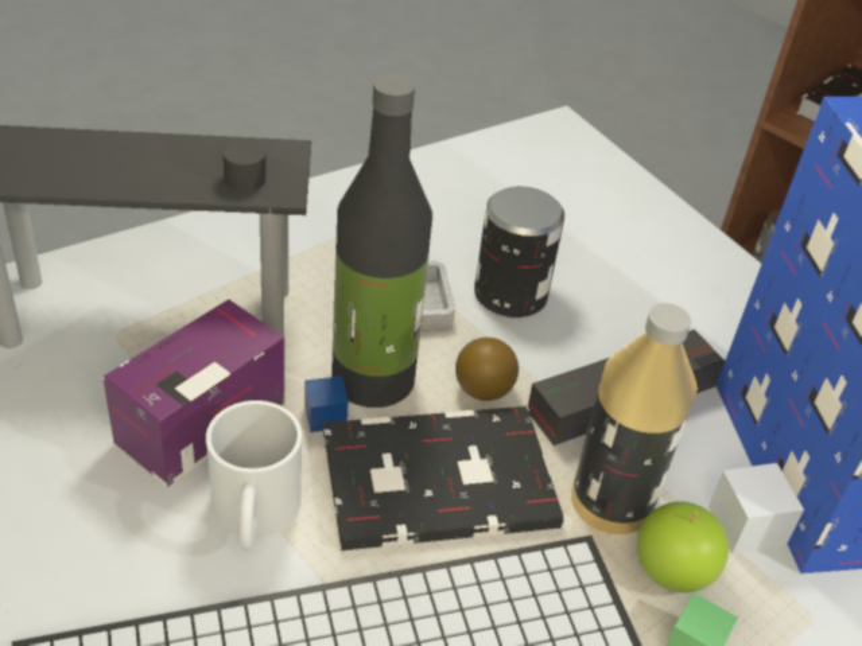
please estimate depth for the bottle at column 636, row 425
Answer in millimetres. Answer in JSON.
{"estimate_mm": 801}
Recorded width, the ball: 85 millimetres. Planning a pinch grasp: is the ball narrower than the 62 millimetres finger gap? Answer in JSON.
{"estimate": false}
